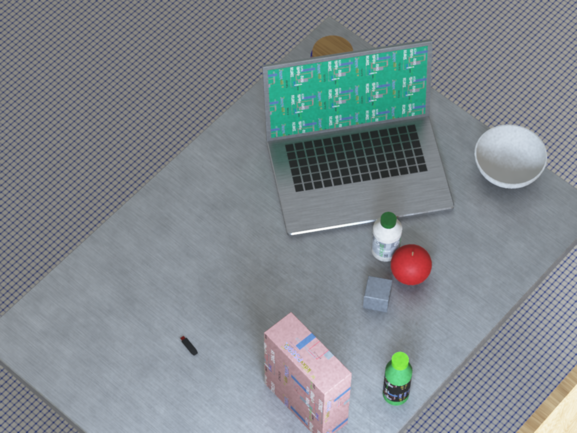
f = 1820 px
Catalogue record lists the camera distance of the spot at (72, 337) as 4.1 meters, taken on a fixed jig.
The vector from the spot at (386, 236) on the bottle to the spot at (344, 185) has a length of 0.2 meters.
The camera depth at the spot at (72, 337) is 4.1 meters.
